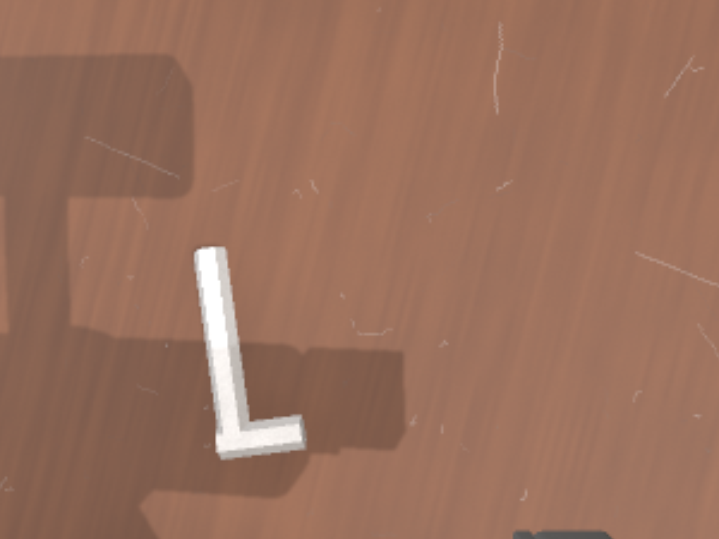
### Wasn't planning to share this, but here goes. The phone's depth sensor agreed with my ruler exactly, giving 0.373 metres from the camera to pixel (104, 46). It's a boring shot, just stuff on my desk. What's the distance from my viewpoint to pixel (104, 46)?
0.373 metres

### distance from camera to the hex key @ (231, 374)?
Roughly 0.344 metres

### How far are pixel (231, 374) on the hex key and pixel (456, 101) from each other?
Roughly 0.124 metres

